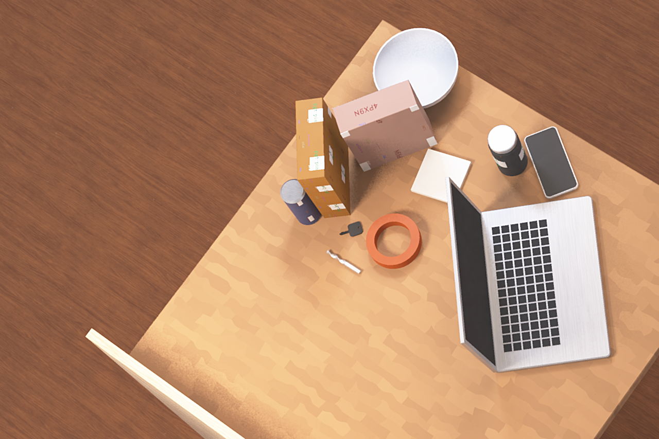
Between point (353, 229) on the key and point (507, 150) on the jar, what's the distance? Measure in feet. 1.2 ft
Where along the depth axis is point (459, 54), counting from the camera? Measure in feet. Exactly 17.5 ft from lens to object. 17.5 ft
